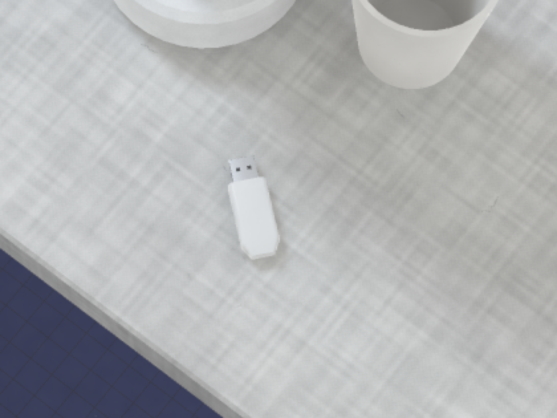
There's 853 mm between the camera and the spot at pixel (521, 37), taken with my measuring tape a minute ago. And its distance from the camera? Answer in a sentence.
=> Seen from the camera, the spot at pixel (521, 37) lies at a depth of 853 mm.
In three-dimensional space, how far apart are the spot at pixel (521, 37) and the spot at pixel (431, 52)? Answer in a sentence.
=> The straight-line distance between the spot at pixel (521, 37) and the spot at pixel (431, 52) is 70 mm.
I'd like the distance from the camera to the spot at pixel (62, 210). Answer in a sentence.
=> Measured from the camera, the spot at pixel (62, 210) is 822 mm away.
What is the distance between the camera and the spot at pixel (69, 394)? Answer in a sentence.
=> In camera coordinates, the spot at pixel (69, 394) has a depth of 1548 mm.
